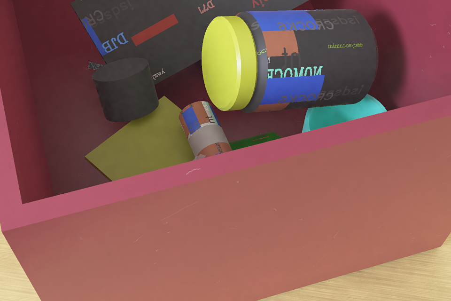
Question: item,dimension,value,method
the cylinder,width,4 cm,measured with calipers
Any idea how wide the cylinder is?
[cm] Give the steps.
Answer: True span ≈ 4.0 cm, as given
Answer: 4.0 cm
